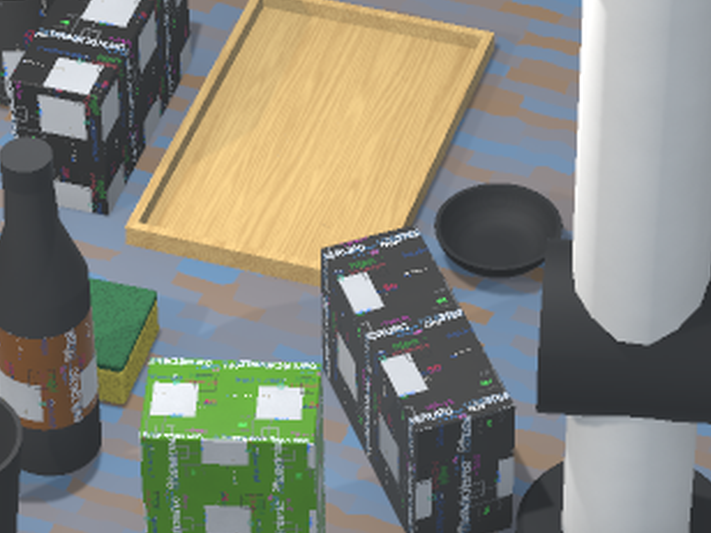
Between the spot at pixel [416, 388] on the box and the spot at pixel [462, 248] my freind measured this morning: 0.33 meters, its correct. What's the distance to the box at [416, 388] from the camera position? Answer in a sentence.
The range from the camera to the box at [416, 388] is 2.85 meters.
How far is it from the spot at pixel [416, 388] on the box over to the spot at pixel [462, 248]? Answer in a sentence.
A string stretched from the spot at pixel [416, 388] on the box to the spot at pixel [462, 248] would measure 0.33 meters.
